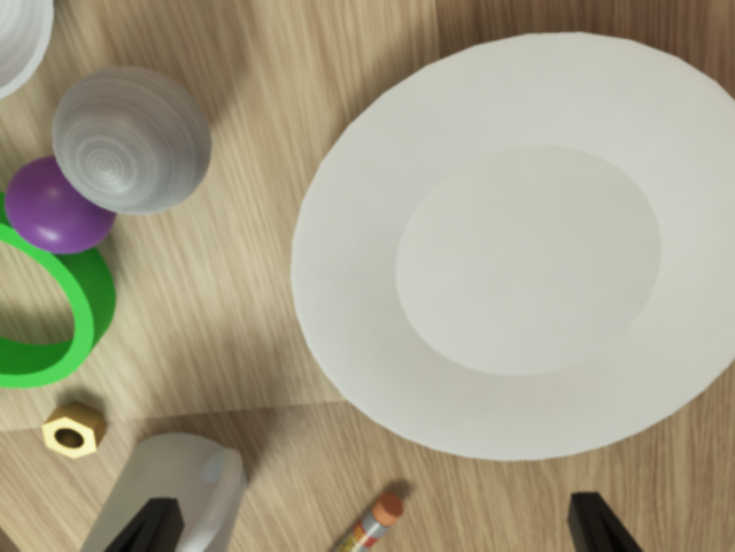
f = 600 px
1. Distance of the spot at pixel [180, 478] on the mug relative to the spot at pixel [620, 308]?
0.238 metres
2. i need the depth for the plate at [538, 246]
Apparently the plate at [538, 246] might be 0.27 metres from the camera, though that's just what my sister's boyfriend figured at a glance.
0.267 metres
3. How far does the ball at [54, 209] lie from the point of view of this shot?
0.236 metres
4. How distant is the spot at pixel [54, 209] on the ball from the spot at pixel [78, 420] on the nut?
0.14 metres
